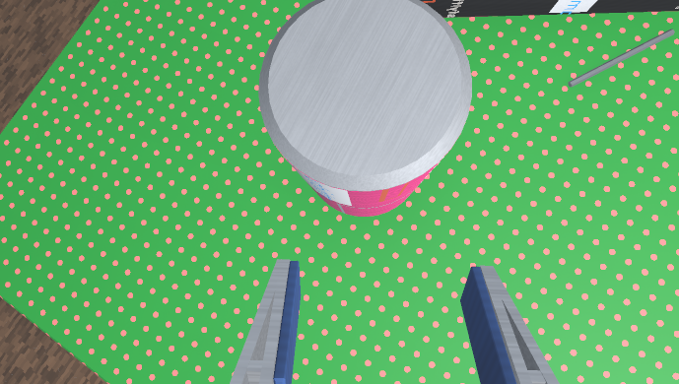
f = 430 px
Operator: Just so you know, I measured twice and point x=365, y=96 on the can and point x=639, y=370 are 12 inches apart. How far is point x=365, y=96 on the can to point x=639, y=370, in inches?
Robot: 12 inches
